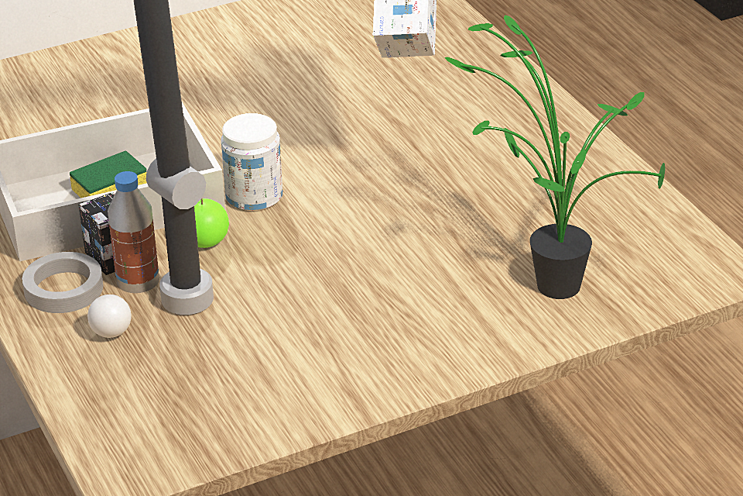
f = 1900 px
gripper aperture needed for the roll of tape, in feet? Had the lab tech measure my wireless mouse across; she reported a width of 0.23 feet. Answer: 0.3
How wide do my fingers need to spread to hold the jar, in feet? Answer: 0.3
